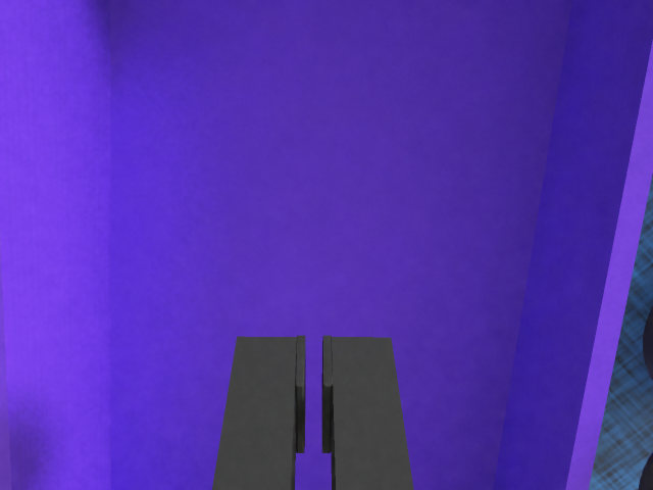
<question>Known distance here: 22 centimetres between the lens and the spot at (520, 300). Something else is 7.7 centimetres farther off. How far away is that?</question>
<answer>29.7 centimetres</answer>
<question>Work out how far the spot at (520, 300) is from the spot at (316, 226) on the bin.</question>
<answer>~7.3 centimetres</answer>
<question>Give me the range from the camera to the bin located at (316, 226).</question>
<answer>~21.9 centimetres</answer>
